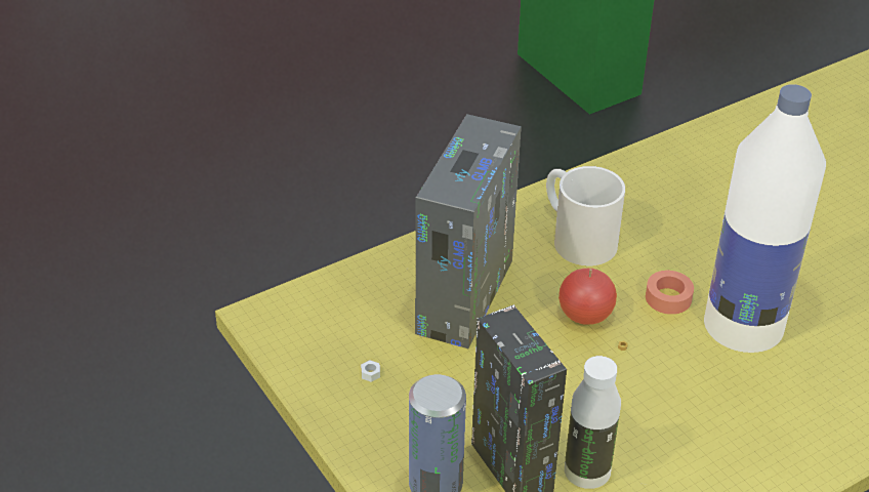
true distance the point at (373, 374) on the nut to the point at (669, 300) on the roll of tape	0.34 m
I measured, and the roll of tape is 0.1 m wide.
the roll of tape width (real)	0.1 m
